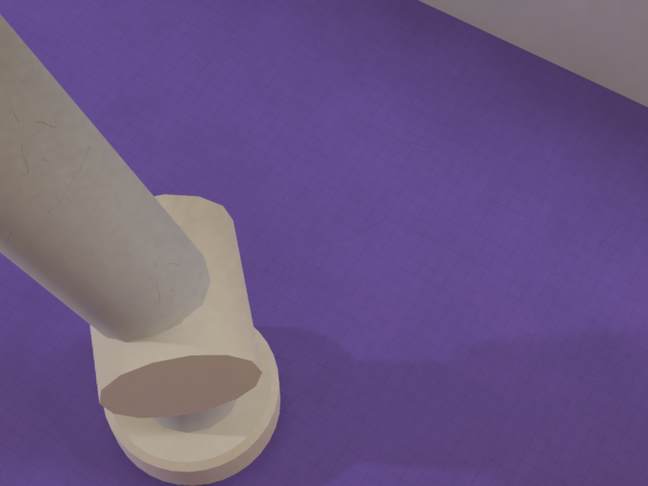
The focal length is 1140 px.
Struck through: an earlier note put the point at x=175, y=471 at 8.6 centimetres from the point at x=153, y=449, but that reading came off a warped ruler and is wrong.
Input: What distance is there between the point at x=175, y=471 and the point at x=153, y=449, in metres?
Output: 0.016
